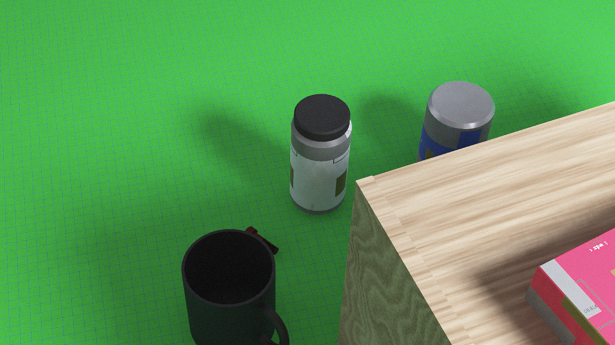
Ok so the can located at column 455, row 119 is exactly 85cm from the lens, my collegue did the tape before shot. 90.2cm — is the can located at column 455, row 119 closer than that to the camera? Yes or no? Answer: Yes.
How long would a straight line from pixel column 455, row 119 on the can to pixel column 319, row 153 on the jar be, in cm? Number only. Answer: 14.1
